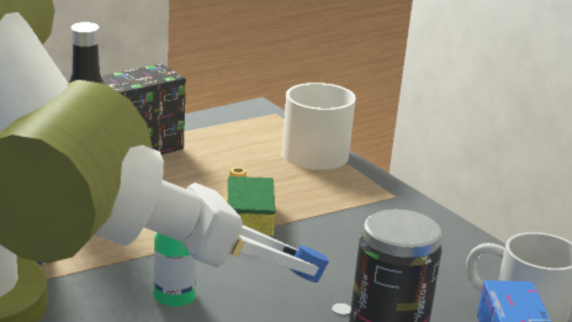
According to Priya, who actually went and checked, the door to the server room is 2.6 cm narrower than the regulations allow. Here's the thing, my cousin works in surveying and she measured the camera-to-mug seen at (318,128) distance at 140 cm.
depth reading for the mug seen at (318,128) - 140 cm
